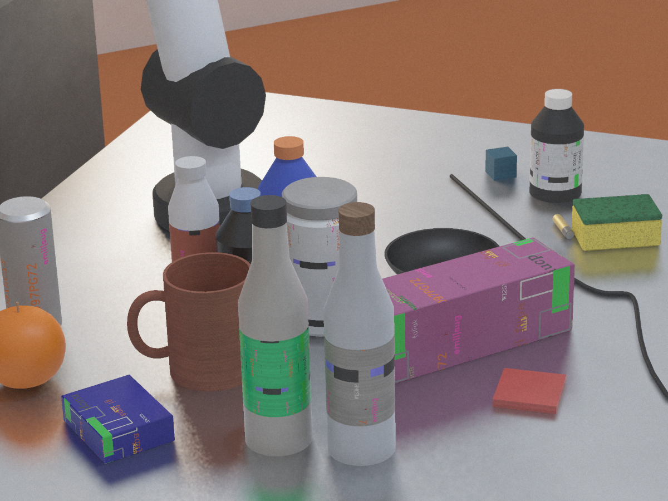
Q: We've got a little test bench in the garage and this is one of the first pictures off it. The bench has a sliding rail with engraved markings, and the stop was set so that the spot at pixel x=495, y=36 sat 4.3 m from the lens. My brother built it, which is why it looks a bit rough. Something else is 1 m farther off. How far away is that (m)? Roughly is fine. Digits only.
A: 5.3
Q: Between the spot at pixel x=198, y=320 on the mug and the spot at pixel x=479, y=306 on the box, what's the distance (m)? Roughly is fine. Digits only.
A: 0.2
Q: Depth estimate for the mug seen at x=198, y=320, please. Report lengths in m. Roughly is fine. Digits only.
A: 1.4
